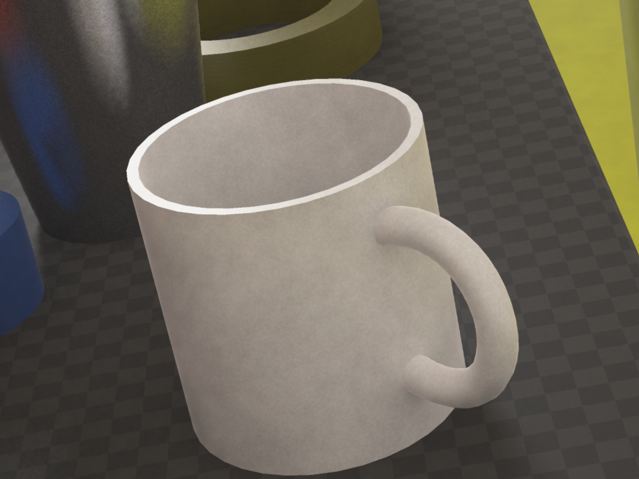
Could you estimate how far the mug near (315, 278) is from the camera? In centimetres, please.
It's 41.3 centimeters away.
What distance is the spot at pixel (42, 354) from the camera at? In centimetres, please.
The camera is 52.1 centimeters from the spot at pixel (42, 354).
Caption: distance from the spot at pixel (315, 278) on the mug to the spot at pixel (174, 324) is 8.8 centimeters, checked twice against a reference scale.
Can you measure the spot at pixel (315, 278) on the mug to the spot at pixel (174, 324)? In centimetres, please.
I'll go with the given 8.8 centimeters.
